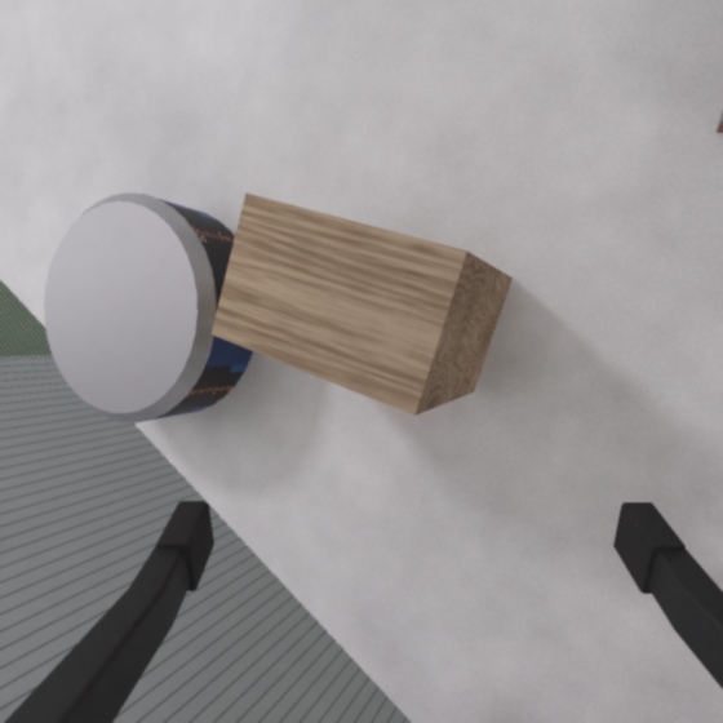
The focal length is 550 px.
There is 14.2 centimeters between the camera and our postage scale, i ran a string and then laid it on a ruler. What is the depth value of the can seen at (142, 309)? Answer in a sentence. It's about 19.4 centimeters away.
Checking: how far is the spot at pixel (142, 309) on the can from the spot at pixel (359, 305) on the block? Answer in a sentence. It comes to 10 centimeters.
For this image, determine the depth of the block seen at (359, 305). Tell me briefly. 13.1 centimeters.
